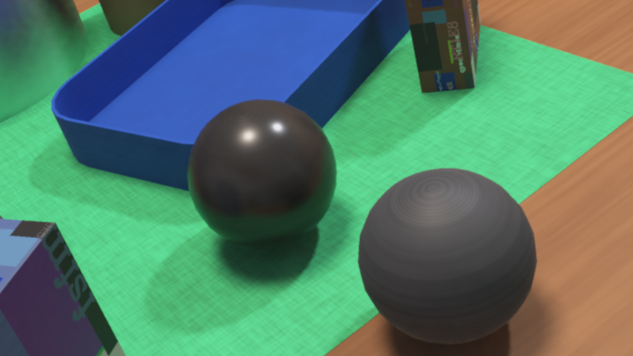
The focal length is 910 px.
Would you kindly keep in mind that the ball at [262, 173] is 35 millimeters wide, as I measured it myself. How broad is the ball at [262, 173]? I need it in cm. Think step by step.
Actual size ≈ 3.5 cm, as given
So the width is 3.5 cm.
